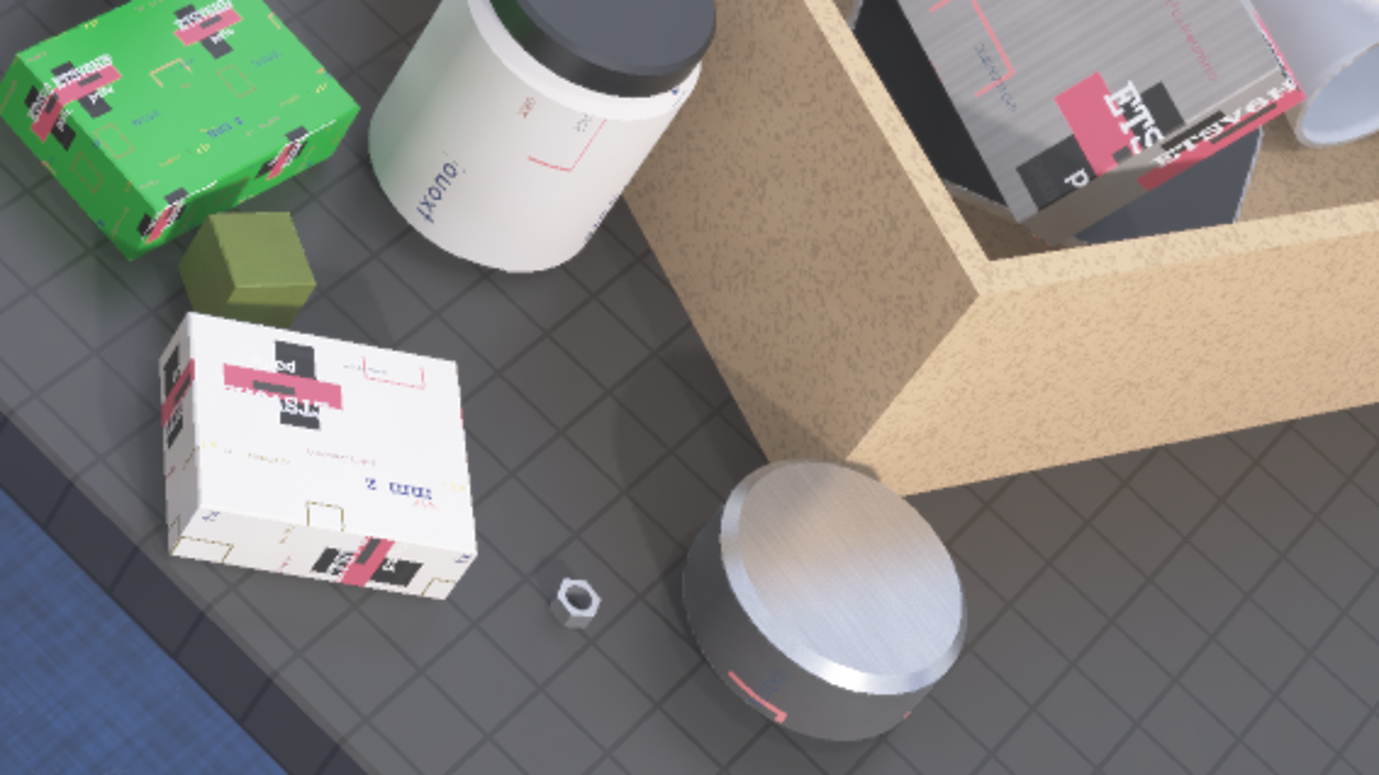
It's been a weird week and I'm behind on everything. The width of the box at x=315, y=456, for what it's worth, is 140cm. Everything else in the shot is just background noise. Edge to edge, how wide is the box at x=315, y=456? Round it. 140cm can't be right. It looks like about 9cm.
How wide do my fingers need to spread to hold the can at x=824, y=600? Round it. 8cm
